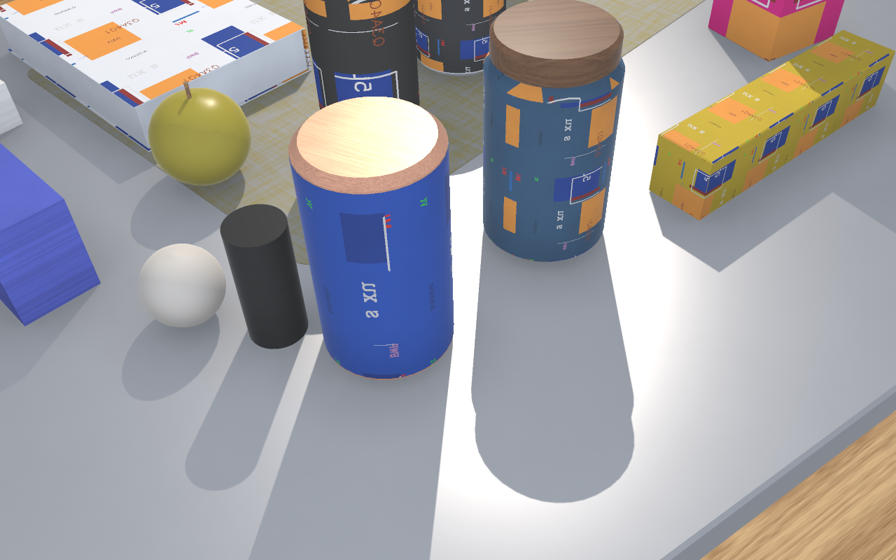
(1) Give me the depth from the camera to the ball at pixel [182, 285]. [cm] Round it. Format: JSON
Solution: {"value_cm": 41}
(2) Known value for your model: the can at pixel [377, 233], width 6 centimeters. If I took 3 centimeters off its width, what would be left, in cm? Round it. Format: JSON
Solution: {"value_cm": 3}
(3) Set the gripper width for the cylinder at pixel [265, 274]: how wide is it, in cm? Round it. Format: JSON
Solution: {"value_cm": 3}
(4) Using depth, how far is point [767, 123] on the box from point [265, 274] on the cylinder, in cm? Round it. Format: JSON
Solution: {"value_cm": 28}
